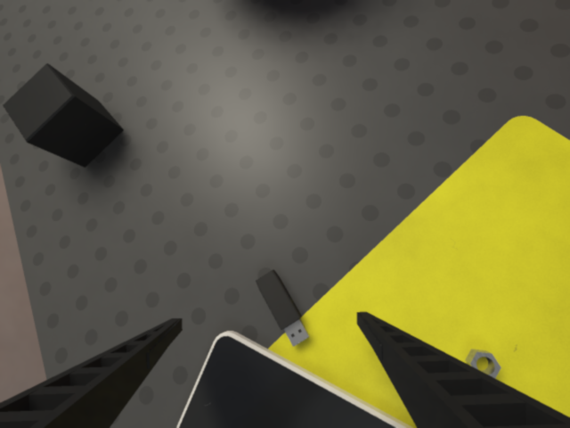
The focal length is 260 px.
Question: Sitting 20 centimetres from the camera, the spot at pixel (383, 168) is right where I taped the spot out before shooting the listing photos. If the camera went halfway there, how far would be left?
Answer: 10 centimetres

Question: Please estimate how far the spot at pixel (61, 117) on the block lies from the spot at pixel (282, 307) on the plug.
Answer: approximately 23 centimetres

